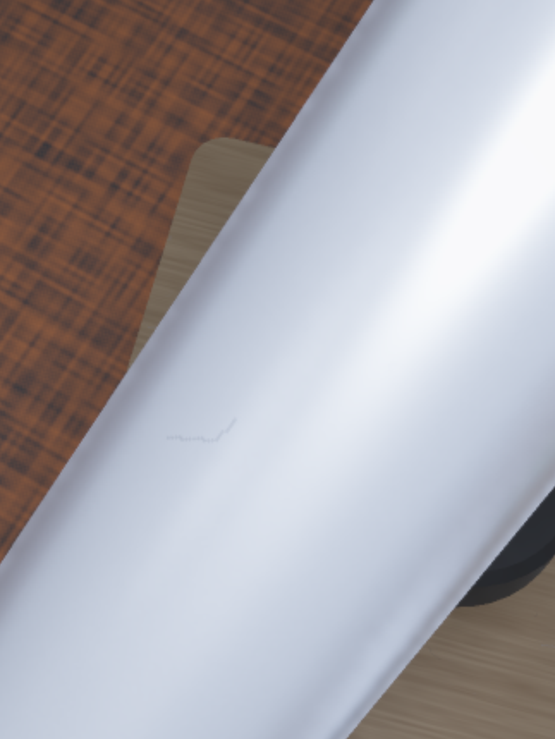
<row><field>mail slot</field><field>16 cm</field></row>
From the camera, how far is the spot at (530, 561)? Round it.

48 cm

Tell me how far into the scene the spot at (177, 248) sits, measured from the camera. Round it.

56 cm

